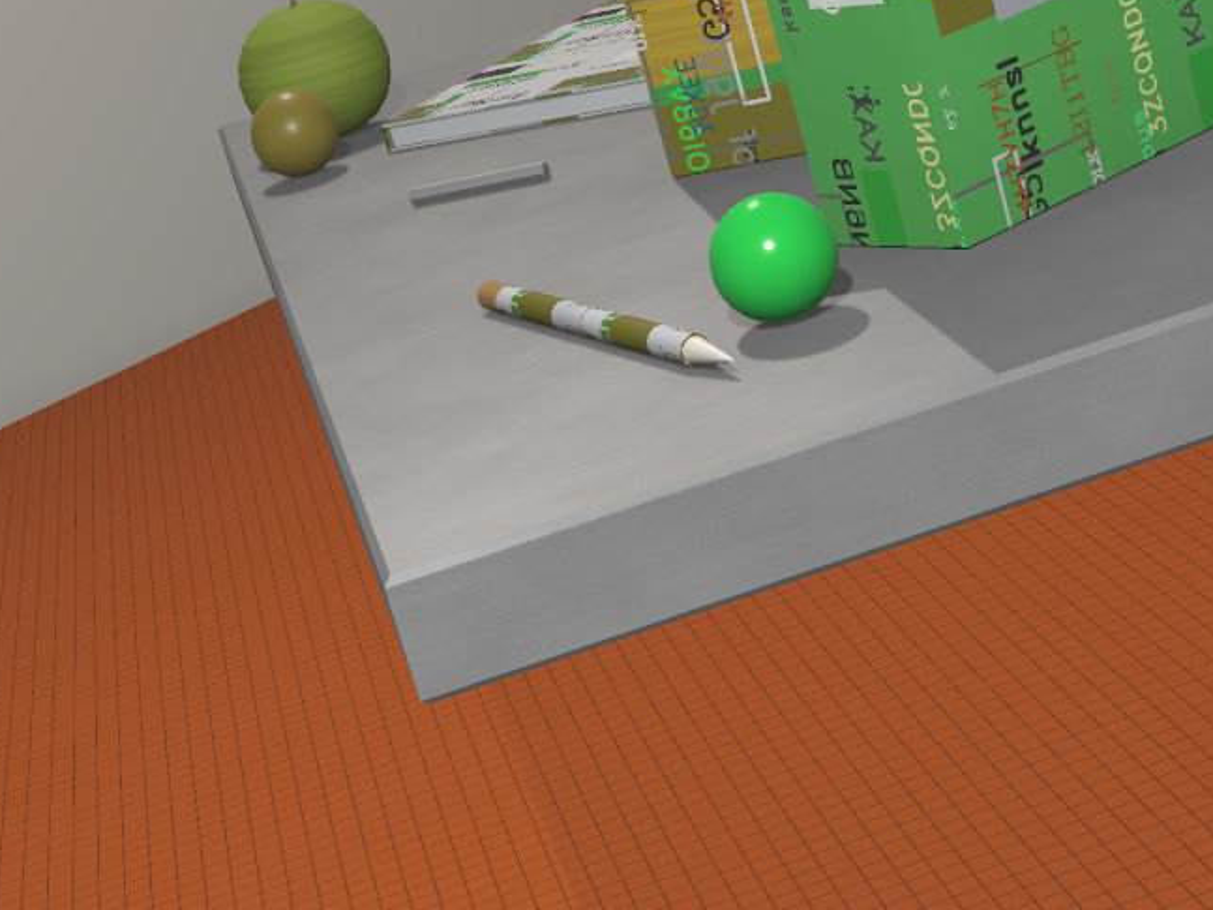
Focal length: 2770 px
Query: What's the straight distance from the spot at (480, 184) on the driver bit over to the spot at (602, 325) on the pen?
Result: From the spot at (480, 184) on the driver bit to the spot at (602, 325) on the pen it is 25.3 centimetres.
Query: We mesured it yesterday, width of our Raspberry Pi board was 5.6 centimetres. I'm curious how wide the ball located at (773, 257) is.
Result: The true width of the ball located at (773, 257) is 3.1 centimetres.
